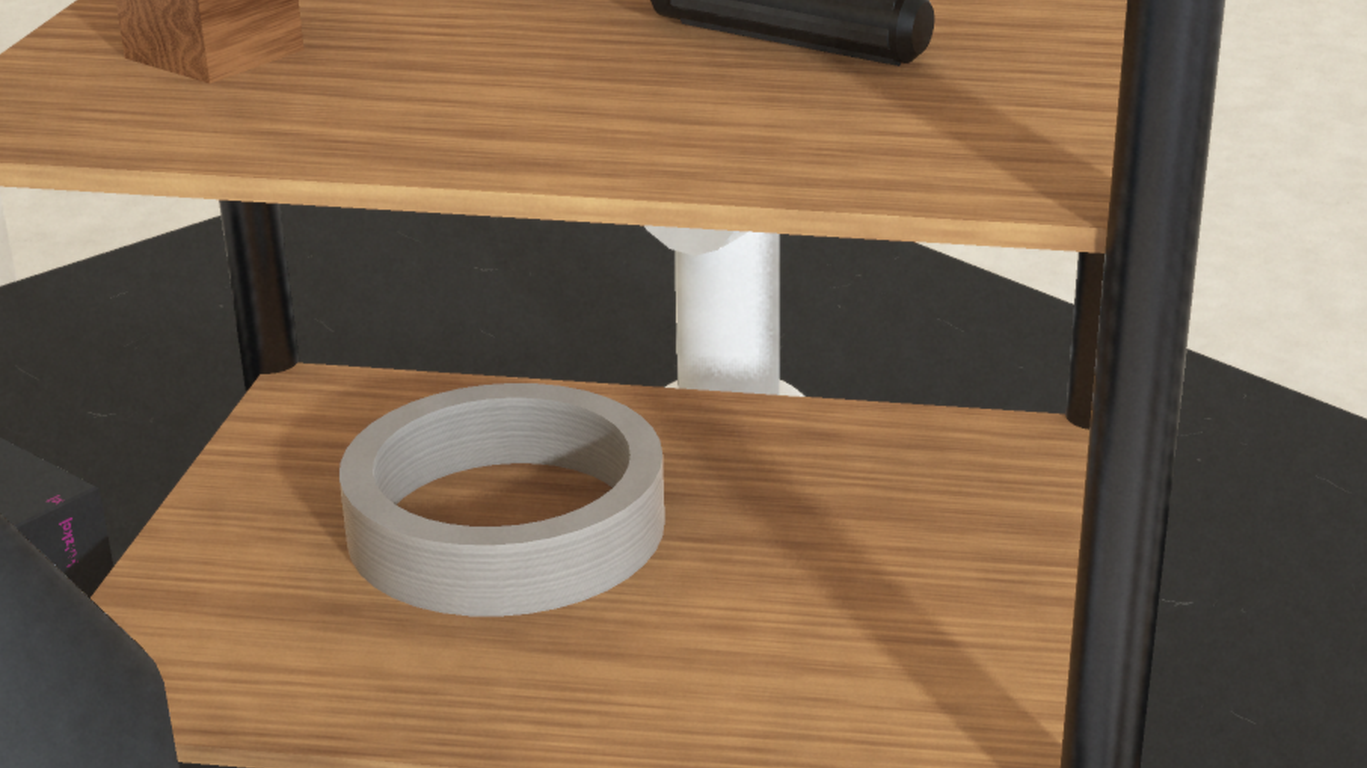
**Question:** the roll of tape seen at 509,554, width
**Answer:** roughly 9.1 cm

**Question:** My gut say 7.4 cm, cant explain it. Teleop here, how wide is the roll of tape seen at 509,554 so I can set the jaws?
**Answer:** It measures about 9.1 cm.

